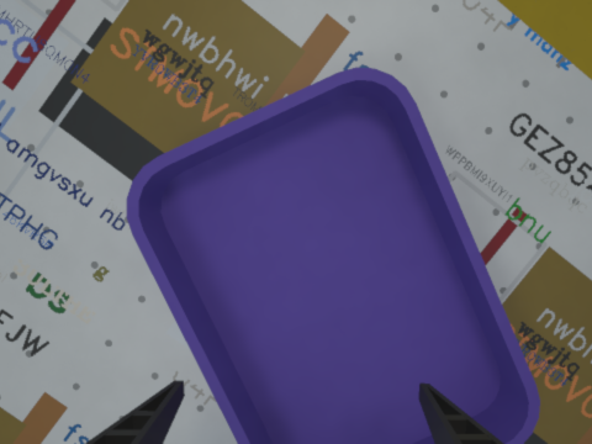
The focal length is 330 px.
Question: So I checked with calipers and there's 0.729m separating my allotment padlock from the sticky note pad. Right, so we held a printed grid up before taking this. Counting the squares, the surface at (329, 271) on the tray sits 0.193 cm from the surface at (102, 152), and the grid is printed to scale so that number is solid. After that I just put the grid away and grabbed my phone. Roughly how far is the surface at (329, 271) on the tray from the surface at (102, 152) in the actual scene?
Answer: I think there's been a mix-up: it looks like 0.193m, not 0.193 cm.

